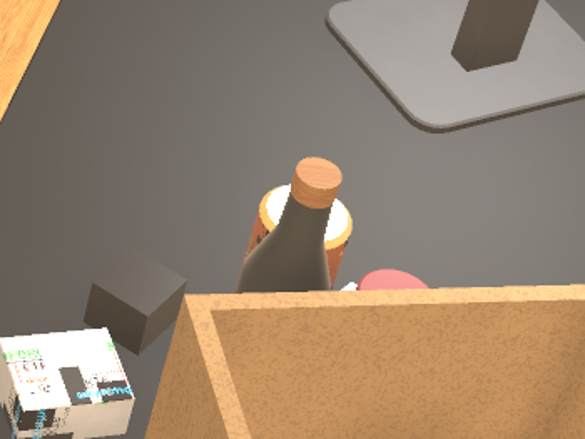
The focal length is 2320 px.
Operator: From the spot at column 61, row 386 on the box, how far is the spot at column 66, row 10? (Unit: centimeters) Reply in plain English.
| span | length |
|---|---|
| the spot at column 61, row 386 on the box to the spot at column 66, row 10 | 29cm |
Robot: Based on your figure, 29cm.
